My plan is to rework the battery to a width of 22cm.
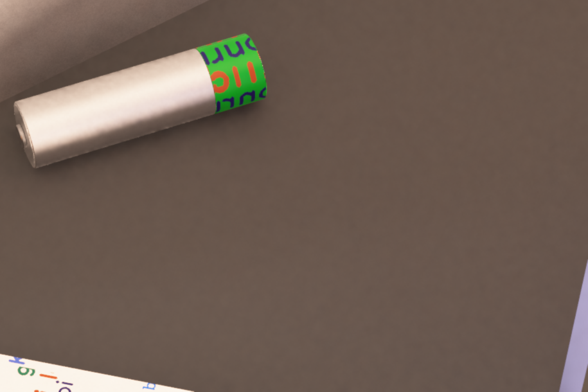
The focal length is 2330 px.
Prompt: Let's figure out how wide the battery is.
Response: 1.8cm

